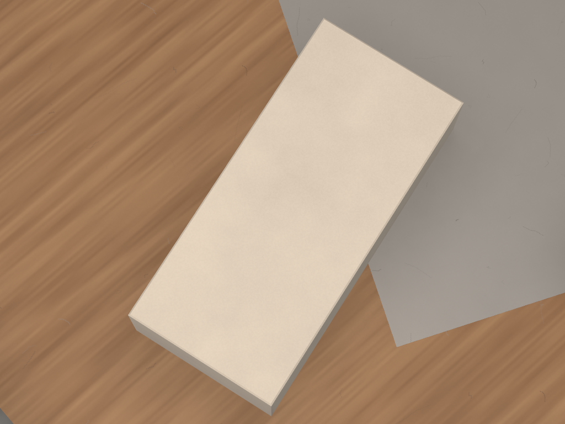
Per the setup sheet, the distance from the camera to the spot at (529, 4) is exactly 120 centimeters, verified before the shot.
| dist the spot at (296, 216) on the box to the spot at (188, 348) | 11 centimeters |
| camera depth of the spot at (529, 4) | 120 centimeters |
